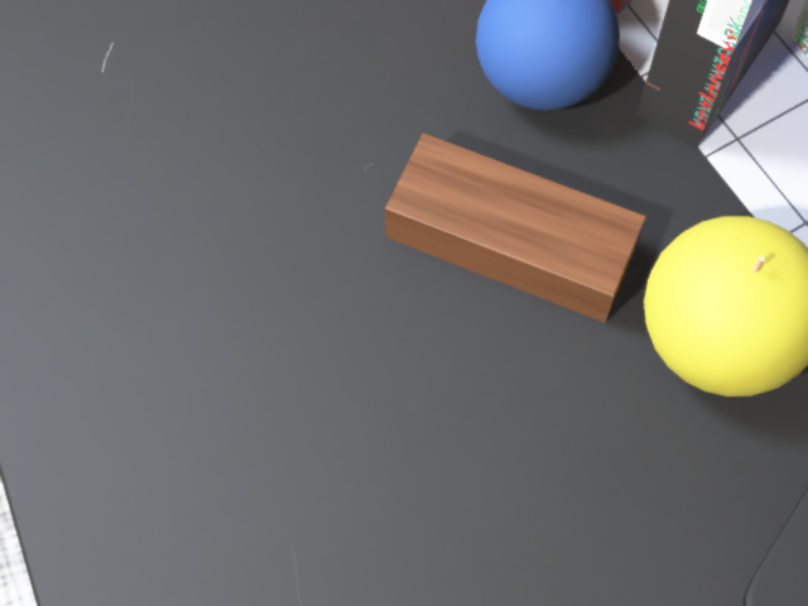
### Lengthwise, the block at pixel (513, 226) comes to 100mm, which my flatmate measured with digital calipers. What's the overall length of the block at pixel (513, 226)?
100mm.

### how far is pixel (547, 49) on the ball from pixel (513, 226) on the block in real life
75mm.

